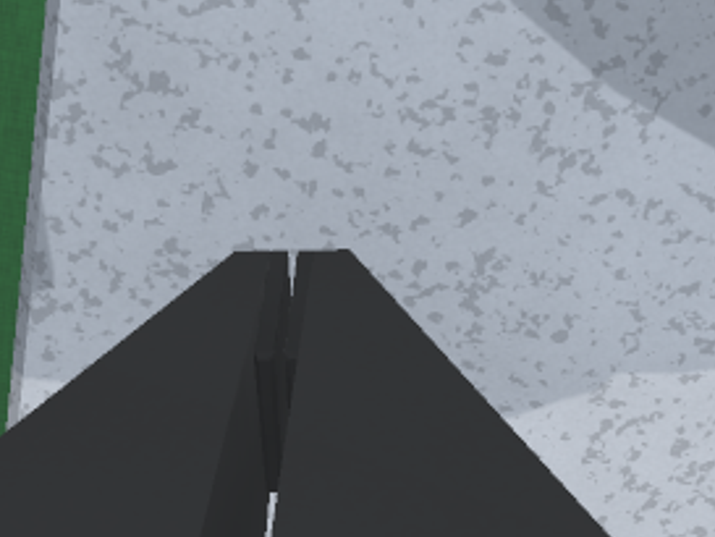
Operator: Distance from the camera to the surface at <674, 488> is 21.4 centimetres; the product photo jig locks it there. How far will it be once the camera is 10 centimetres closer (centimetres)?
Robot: 11.4 centimetres
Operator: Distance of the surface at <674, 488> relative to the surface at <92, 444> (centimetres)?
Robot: 14.1 centimetres
